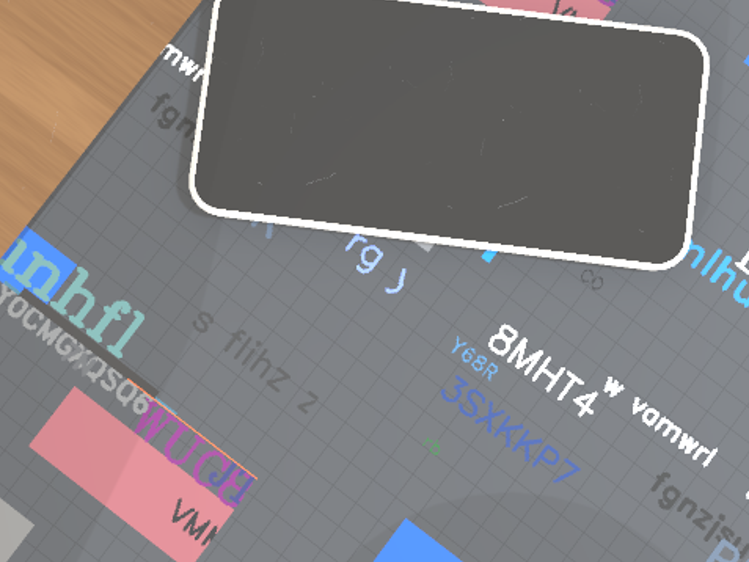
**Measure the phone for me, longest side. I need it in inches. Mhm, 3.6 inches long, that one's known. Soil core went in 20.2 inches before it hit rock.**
3.6

